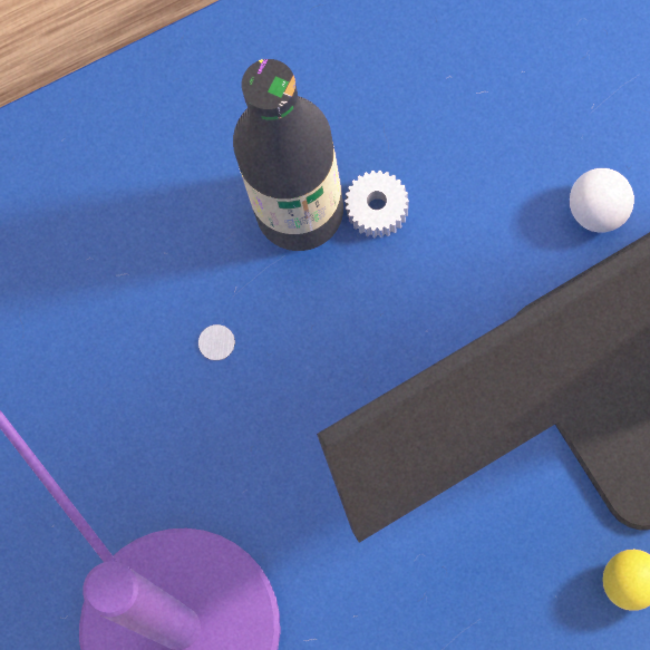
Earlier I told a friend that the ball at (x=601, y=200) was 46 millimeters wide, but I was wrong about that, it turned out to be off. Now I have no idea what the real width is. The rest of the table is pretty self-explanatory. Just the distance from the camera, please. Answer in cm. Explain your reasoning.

Real span ≈ 4.2 cm
Edges: (579, 177), (624, 222)
Span in the image = sqrt((624 - 579)^2 + (222 - 177)^2) = 64 px
Focal length ≈ 1840 px
Distance from the camera = focal length * real span / span in the image = 1840 * 4.2 / 64 = 120.8 cm
